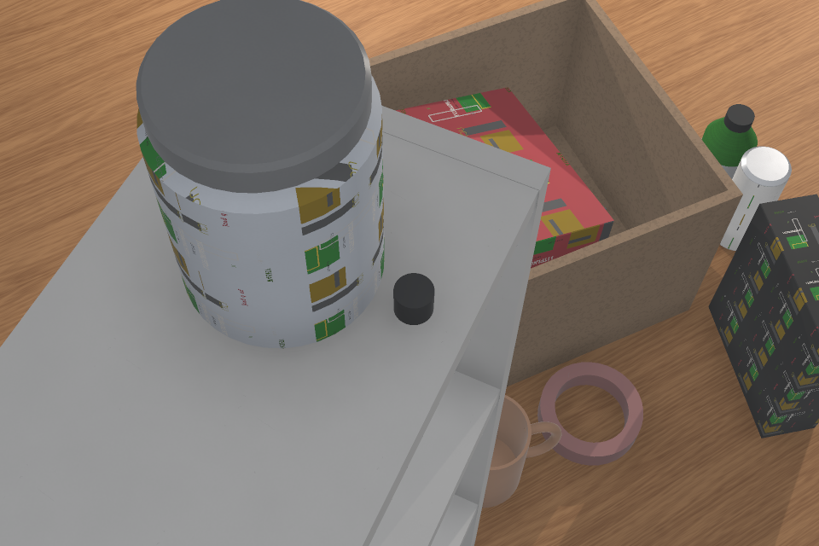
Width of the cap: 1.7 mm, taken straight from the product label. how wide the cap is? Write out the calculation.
1.7 mm can't be right, so I'll go by the picture.
Depth ≈ 44.6 cm
Edges: (393, 299), (433, 299)
Size in pixels = 433 − 393 = 40 px
Focal length ≈ 1080 px
Actual size = depth × size in pixels ÷ focal length = 44.6 × 40 ÷ 1080 = 1.7 cm
